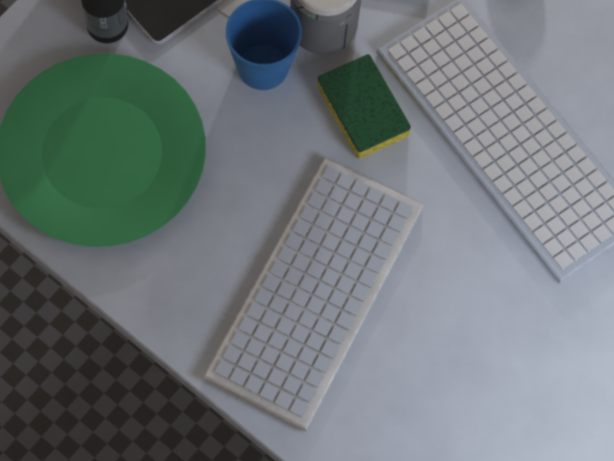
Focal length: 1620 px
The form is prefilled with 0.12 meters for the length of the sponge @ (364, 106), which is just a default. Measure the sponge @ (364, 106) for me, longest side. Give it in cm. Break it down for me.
Distance from the camera ≈ 191.7 cm
Opposite edges: (341, 65), (385, 146)
Apparent span = √((385 − 341)² + (146 − 65)²) = 92 px
Actual span = distance from the camera × apparent span / focal length = 191.7 × 92 / 1620 = 10.9 cm
